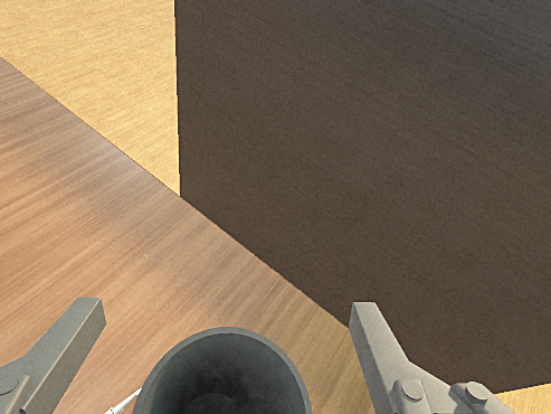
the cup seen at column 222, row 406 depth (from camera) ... 23.5 centimeters
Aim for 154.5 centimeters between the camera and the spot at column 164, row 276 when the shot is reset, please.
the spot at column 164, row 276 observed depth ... 28.5 centimeters
